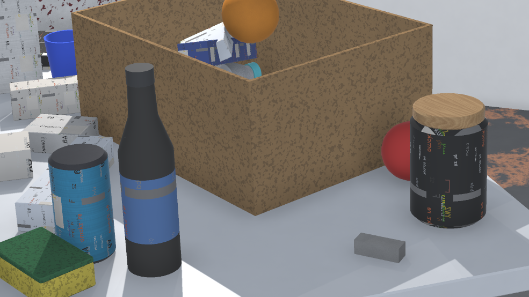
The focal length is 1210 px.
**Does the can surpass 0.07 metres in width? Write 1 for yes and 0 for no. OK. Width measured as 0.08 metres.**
1

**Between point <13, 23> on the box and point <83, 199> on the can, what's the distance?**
0.75 metres

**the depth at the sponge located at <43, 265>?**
The depth is 1.58 metres.

